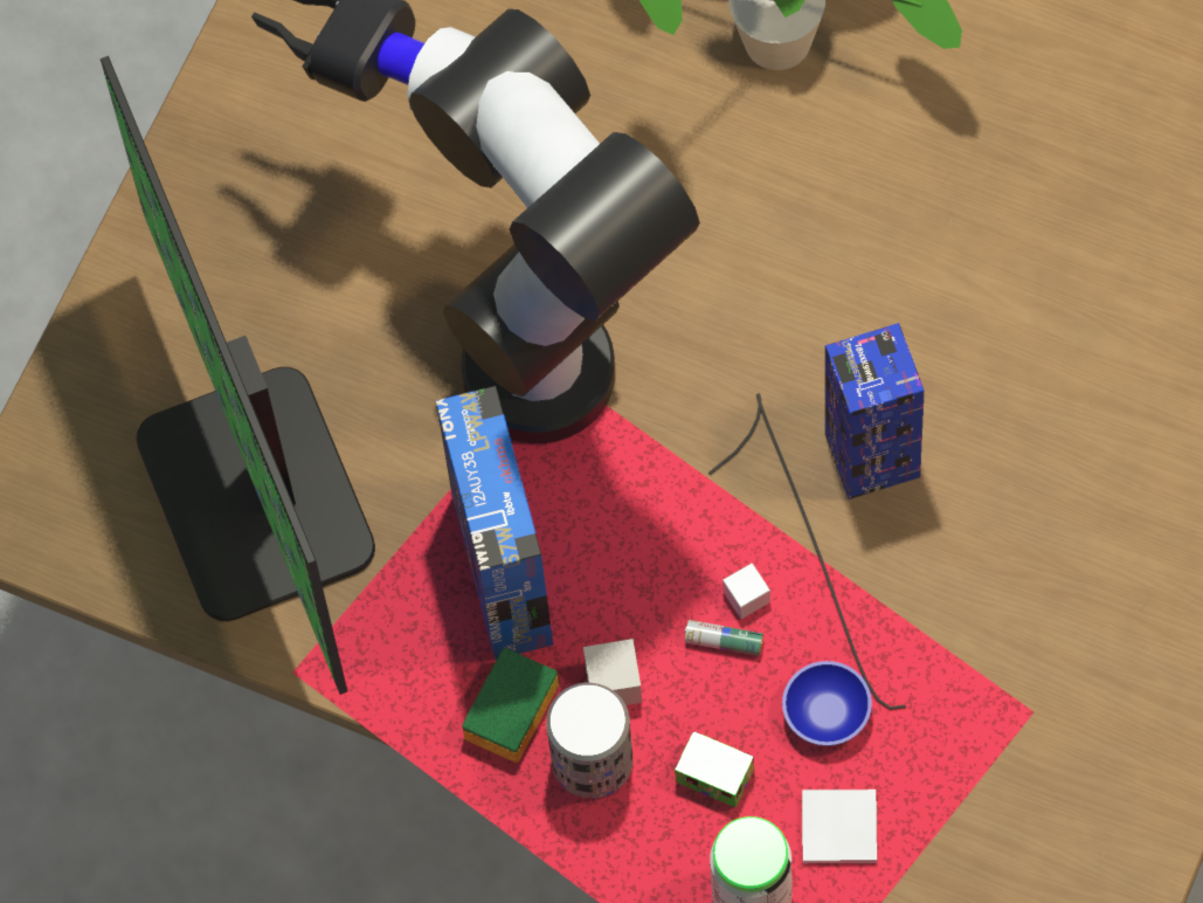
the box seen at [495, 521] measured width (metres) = 0.06
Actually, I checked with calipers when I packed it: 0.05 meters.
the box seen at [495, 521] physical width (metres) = 0.05
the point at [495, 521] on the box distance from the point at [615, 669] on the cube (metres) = 0.18
